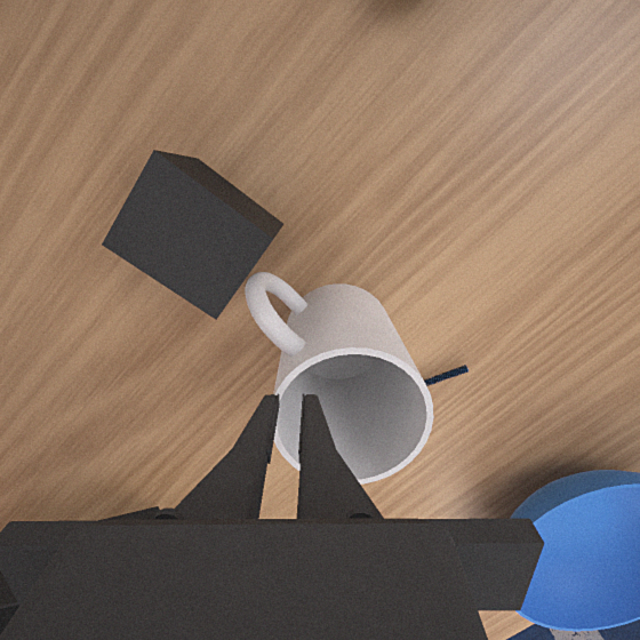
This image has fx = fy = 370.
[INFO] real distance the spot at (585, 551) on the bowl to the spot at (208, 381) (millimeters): 365
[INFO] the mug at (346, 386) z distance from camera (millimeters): 252
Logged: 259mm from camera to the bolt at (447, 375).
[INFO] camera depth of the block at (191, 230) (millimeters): 165
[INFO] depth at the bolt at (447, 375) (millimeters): 259
